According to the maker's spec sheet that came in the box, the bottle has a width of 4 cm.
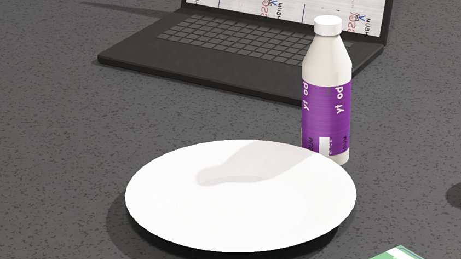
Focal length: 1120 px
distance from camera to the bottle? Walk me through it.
True span ≈ 4.0 cm (your figure)
Endpoints: (301, 89), (350, 90)
Span in pixels = √((350 - 301)² + (90 - 89)²) = 49 px
Depth = focal length × true span / span in pixels = 1120 × 4.0 / 49 = 91.4 cm
